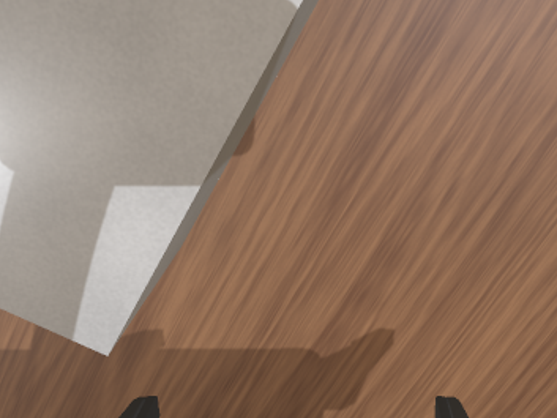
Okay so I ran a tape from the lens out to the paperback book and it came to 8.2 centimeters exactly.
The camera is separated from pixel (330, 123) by 10.4 centimeters.
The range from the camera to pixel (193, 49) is 6.4 centimeters.
